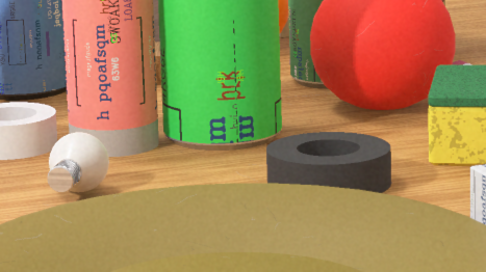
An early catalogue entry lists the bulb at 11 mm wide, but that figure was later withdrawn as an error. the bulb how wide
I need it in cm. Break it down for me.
Depth ≈ 97.2 cm
Endpoints: (49, 160), (108, 166)
Apparent span = √((108 - 49)² + (166 - 160)²) = 59 px
Focal length ≈ 1930 px
Actual span = depth × apparent span / focal length = 97.2 × 59 / 1930 = 3.0 cm
